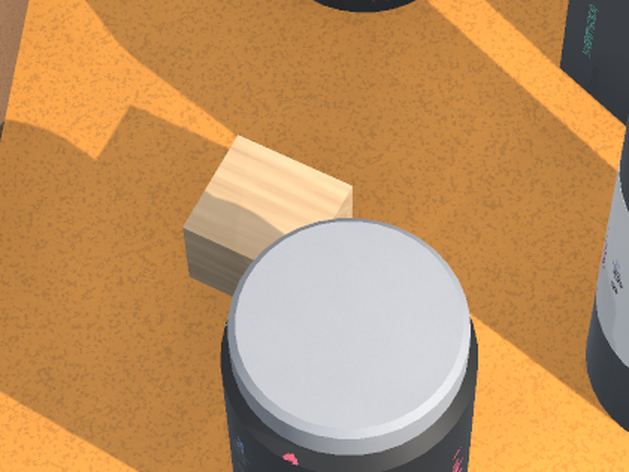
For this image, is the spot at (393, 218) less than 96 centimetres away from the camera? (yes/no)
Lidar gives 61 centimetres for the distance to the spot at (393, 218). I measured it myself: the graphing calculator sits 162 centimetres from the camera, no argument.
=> Yes
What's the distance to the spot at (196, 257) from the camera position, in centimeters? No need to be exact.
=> 59
